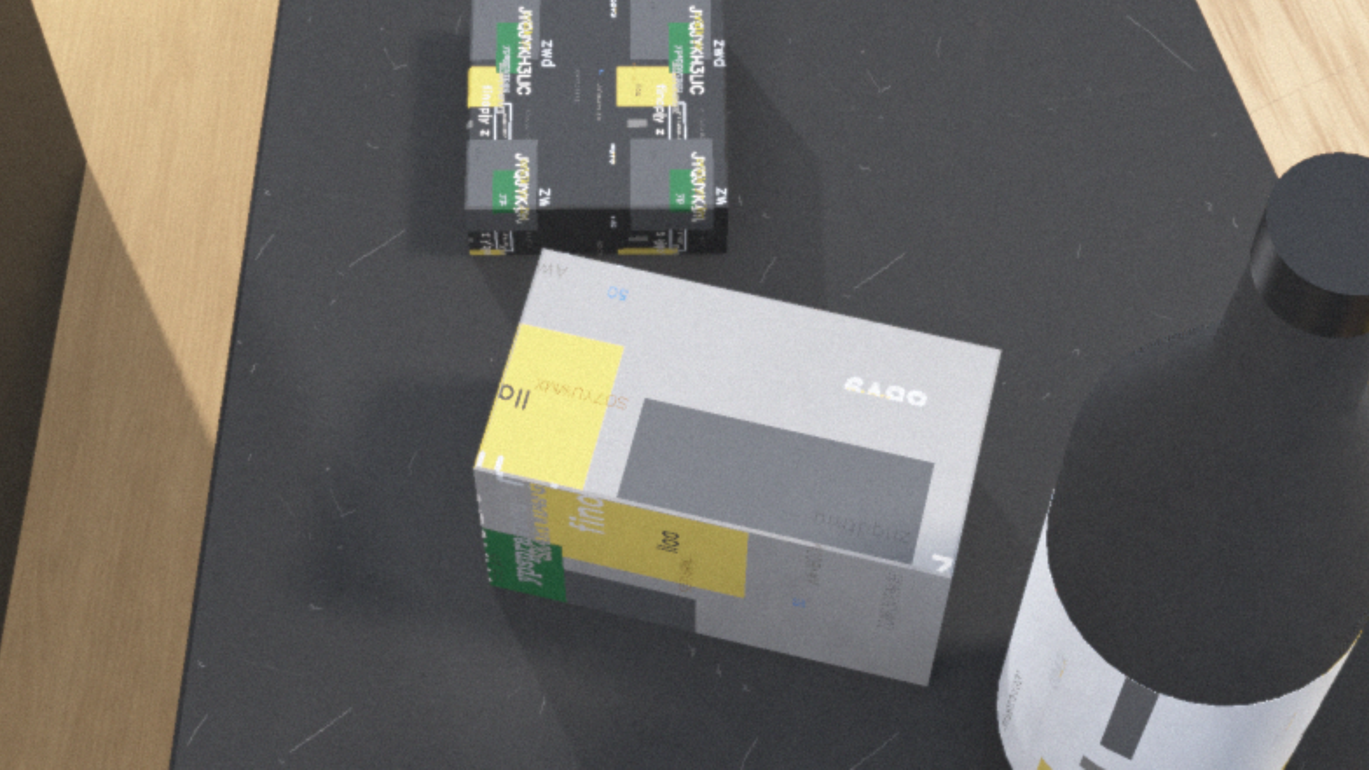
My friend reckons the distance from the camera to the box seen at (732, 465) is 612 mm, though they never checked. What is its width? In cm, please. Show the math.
Depth ≈ 73.7 cm
Opposite edges: (491, 413), (963, 518)
Size in pixels = √((963 − 491)² + (518 − 413)²) = 484 px
Focal length ≈ 2870 px
Actual size = depth × size in pixels ÷ focal length = 73.7 × 484 ÷ 2870 = 12.4 cm
